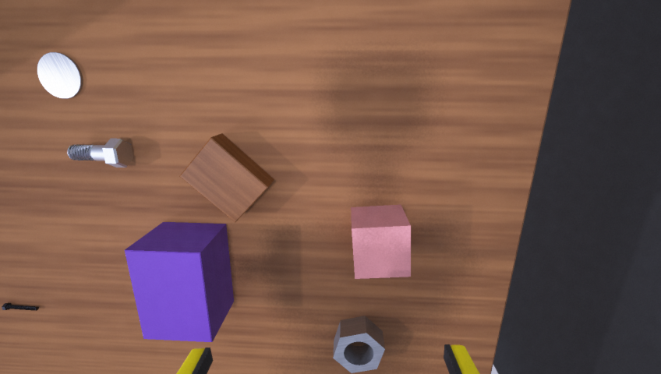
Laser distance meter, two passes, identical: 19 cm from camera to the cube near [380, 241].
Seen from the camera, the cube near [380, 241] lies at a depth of 19 cm.
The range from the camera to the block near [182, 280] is 19.6 cm.
